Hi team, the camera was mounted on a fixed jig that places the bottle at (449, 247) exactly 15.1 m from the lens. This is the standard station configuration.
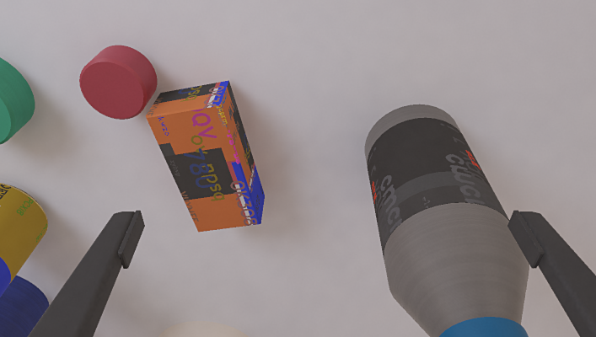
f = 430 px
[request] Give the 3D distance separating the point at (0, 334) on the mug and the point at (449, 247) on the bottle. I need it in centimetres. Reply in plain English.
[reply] Roughly 30.5 cm.
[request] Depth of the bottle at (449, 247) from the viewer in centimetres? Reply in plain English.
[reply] 15.1 m can't be right. It looks like about 15.1 cm.
